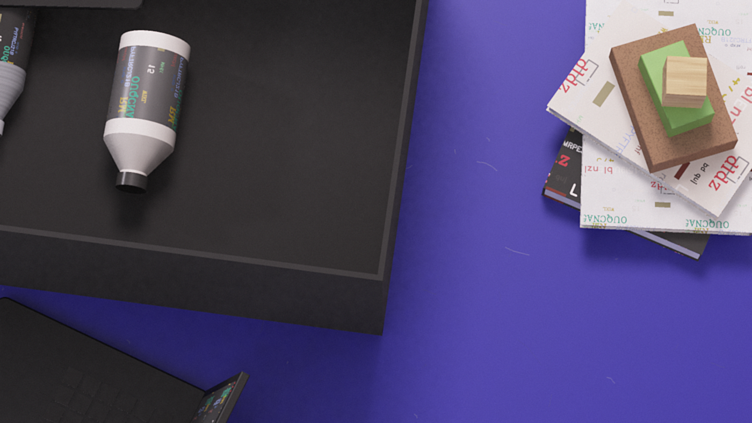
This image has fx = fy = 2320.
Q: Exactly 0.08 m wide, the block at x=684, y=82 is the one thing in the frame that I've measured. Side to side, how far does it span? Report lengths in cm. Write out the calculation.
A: True size ~ 8.0 cm (given)
So the width is 8.0 cm.
